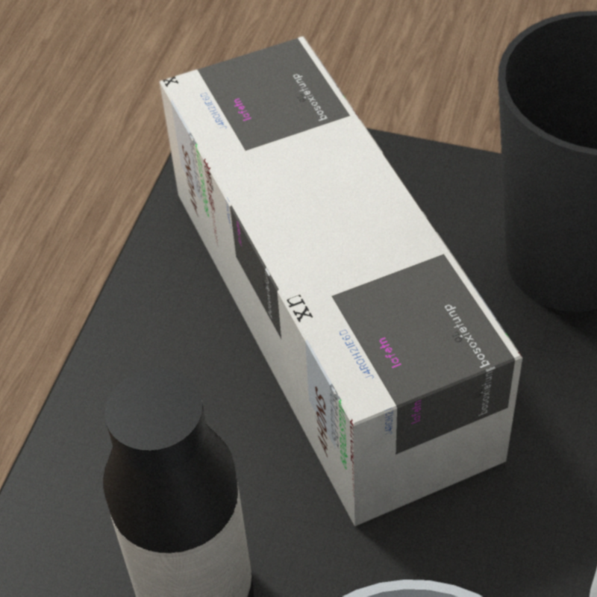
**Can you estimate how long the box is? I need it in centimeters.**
21.2 cm

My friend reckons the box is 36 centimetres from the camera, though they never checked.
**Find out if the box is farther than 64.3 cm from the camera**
no

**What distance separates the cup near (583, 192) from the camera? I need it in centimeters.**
51.9 cm

